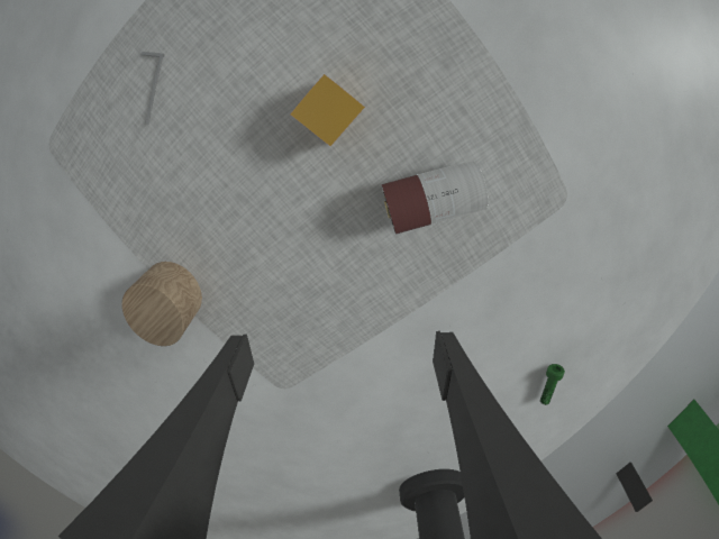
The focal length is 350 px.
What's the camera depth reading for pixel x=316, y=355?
roughly 29.1 centimeters
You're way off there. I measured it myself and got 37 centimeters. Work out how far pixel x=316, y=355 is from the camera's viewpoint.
37 centimeters
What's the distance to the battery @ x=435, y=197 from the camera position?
roughly 25.5 centimeters
